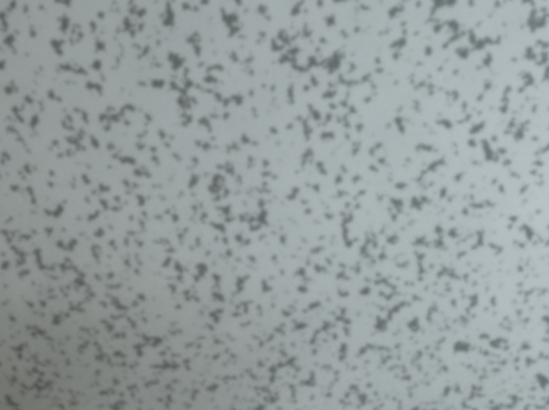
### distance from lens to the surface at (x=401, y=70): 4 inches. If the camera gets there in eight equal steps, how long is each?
0.5 inches

